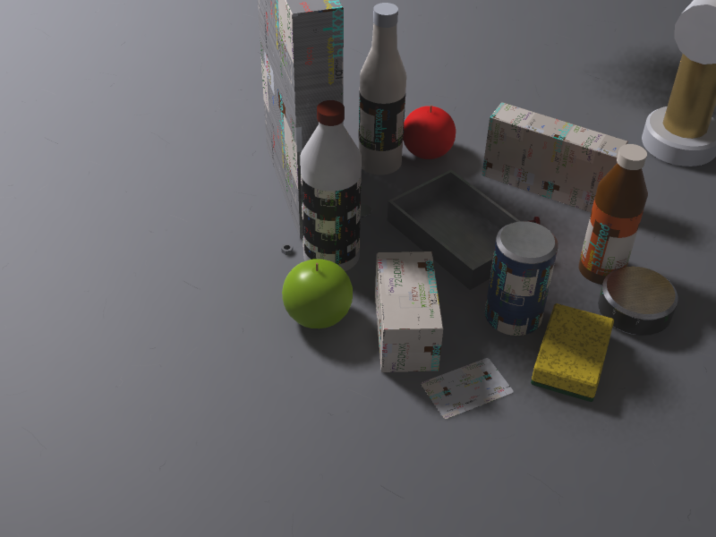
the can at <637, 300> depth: 107 centimeters
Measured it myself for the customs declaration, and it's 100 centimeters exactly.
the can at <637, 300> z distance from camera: 100 centimeters
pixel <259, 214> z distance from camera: 114 centimeters
